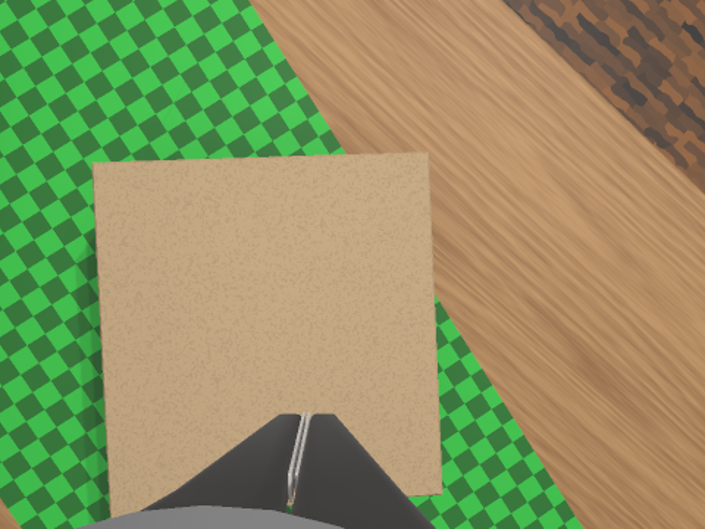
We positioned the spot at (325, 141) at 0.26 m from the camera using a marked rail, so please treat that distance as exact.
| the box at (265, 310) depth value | 0.204 m. |
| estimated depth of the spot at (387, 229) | 0.207 m. |
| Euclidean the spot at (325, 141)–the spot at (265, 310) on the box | 0.097 m. |
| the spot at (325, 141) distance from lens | 0.26 m. |
